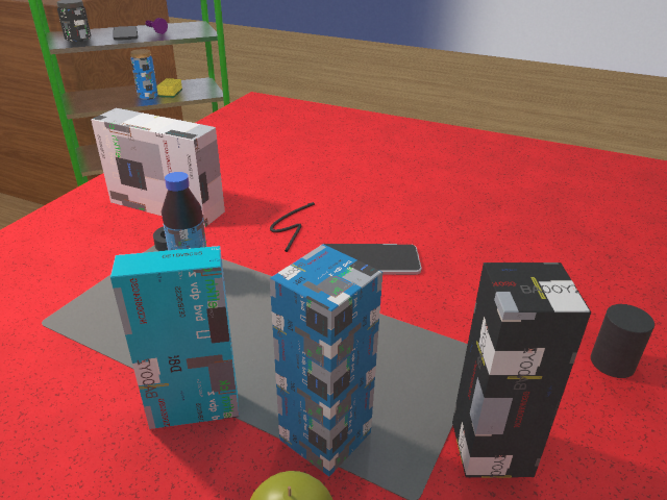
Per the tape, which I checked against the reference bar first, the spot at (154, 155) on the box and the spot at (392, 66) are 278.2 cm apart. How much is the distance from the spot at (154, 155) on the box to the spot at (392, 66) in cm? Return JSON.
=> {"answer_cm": 278.2}
